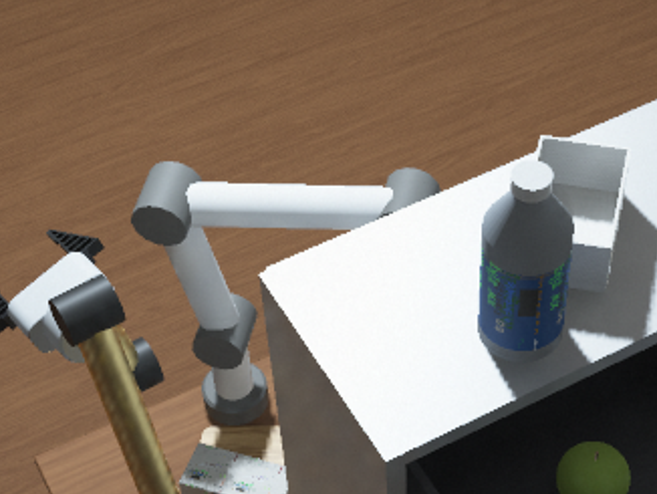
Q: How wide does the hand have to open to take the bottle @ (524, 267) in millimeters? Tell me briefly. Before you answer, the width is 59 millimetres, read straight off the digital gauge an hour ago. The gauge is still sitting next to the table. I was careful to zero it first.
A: 59 millimetres
